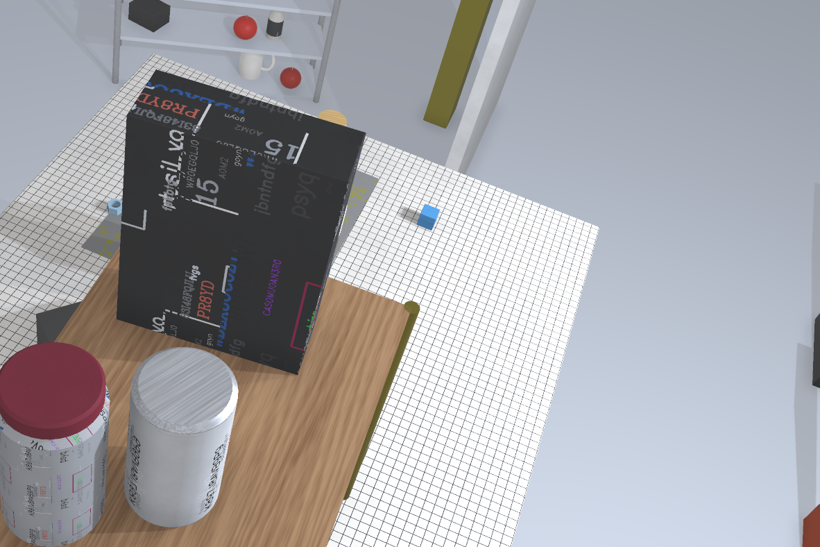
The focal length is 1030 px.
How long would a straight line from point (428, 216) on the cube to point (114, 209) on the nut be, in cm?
41.8 cm
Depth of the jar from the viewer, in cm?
58.7 cm
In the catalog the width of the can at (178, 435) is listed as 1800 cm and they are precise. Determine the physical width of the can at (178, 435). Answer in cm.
Roughly 6.3 cm. The 1800 cm figure must have the wrong number or unit.
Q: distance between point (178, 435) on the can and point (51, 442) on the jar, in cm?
7.4 cm
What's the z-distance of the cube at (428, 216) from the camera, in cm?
139.9 cm
